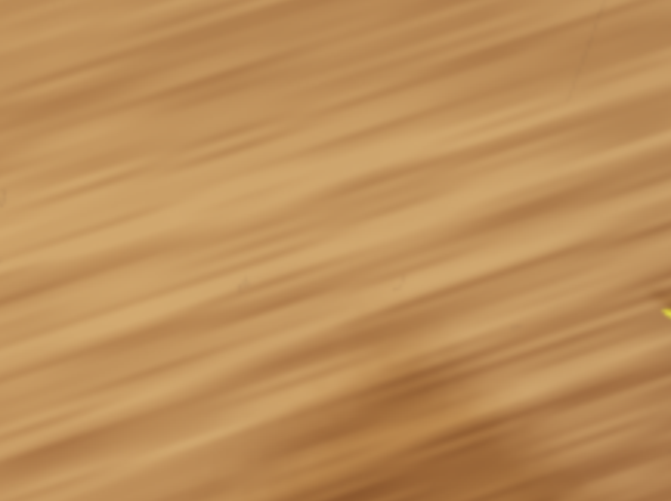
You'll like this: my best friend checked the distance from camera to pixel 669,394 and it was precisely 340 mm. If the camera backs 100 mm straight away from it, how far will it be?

440 mm

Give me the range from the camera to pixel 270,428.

334 mm

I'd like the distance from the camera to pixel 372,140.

328 mm

